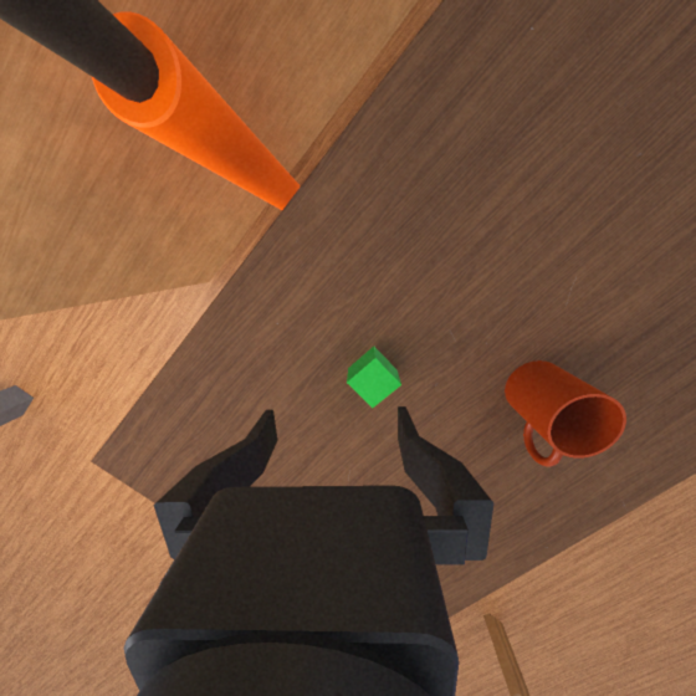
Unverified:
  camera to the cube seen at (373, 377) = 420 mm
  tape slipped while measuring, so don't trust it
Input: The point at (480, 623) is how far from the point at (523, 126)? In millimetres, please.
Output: 2590
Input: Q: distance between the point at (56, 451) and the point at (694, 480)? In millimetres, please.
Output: 3301
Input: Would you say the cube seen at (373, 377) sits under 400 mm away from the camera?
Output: Yes.
